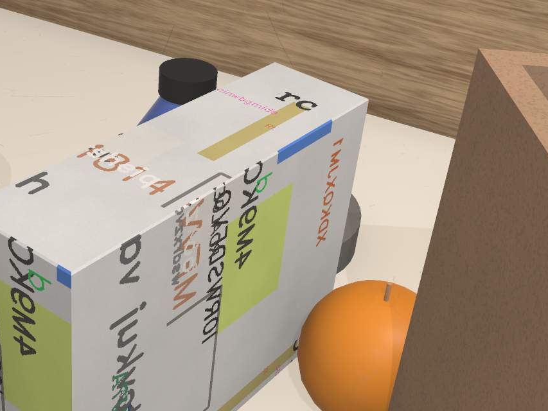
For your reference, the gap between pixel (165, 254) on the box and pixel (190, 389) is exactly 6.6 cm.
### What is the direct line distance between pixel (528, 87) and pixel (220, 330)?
around 13.2 cm

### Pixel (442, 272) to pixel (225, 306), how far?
around 7.6 cm

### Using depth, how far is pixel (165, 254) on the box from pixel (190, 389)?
6.6 cm

